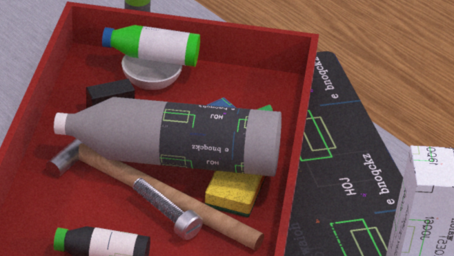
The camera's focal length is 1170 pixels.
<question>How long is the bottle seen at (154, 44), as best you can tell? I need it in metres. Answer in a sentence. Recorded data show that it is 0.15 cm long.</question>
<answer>About 0.15 m, going by the photo. Is 0.15 cm a typo?</answer>
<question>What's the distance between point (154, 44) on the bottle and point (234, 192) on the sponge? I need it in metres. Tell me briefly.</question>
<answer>Straight line: 0.3 m.</answer>
